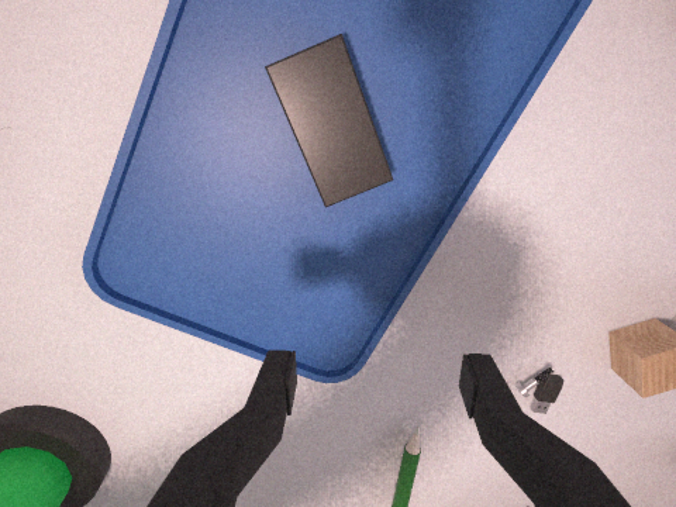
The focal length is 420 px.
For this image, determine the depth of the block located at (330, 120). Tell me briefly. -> About 217 mm.
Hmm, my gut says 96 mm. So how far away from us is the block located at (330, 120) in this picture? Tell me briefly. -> The depth is 217 mm.
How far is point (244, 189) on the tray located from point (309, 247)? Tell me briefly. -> Just about 53 mm.
